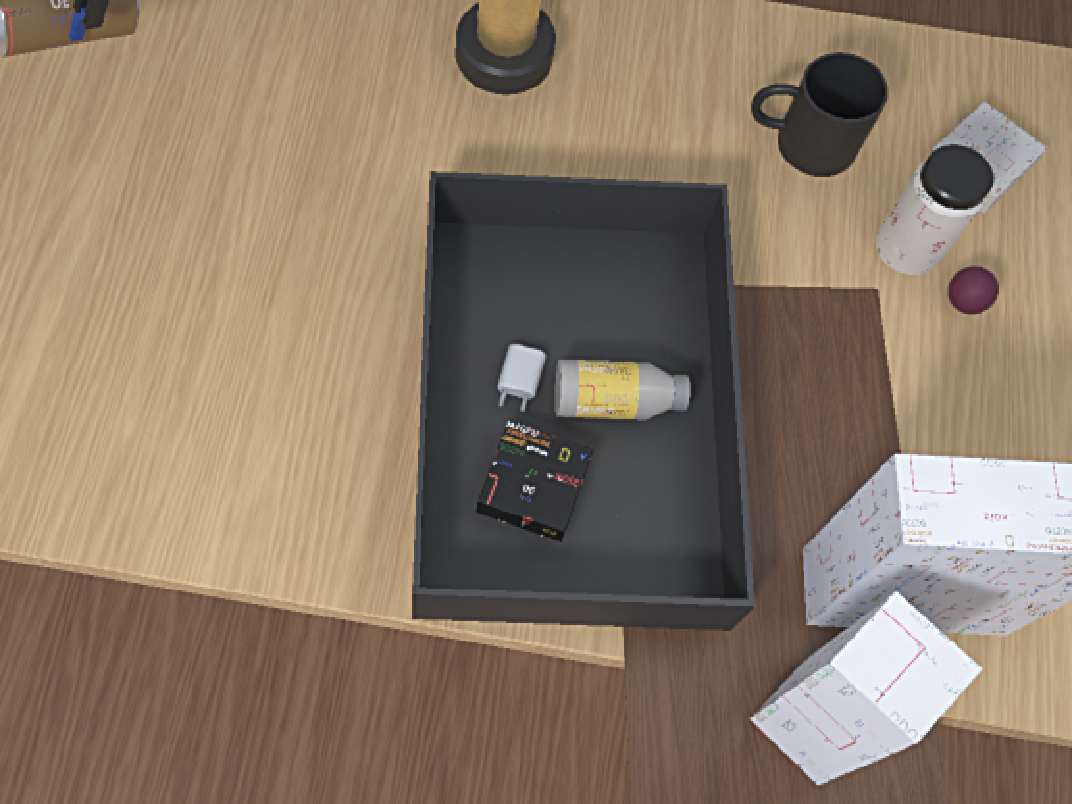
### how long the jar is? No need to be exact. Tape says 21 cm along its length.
21 cm

